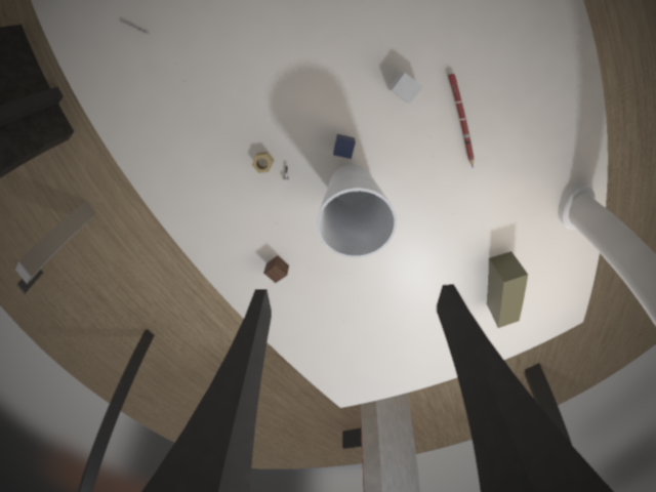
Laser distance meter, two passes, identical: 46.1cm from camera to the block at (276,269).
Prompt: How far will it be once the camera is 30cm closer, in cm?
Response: 16.1cm

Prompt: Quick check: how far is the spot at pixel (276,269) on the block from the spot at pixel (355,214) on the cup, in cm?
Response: 15.7cm

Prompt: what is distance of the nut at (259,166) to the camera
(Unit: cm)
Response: 38.7cm

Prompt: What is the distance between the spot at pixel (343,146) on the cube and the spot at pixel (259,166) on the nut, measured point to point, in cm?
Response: 12.1cm

